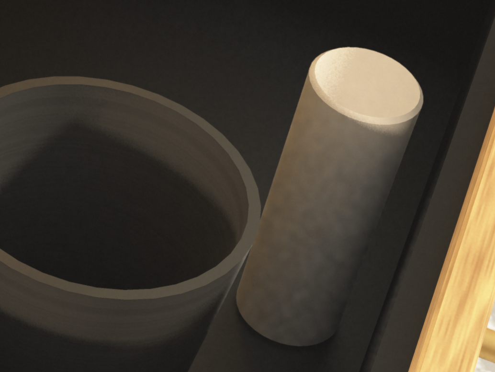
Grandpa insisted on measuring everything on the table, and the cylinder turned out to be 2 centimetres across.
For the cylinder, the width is 2 centimetres.
